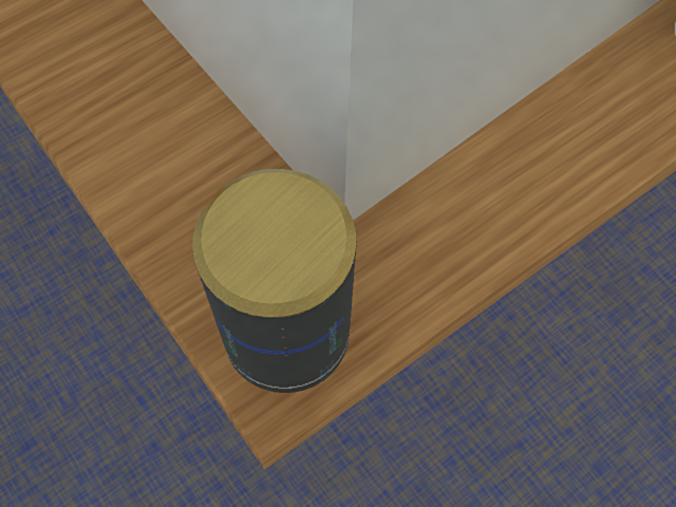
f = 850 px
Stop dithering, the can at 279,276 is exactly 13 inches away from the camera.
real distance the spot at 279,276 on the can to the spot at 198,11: 7.7 inches
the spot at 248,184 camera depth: 13.6 inches
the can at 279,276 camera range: 13 inches
